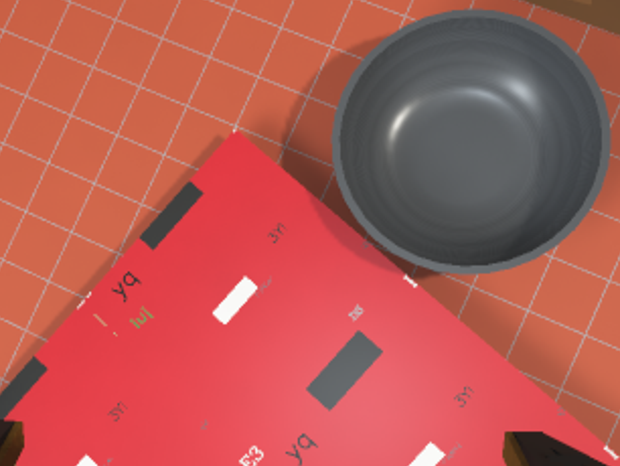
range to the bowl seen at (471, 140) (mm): 358
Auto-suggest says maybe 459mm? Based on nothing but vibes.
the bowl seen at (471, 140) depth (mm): 358
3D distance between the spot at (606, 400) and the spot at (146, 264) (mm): 182
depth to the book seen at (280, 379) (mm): 341
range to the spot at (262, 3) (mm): 380
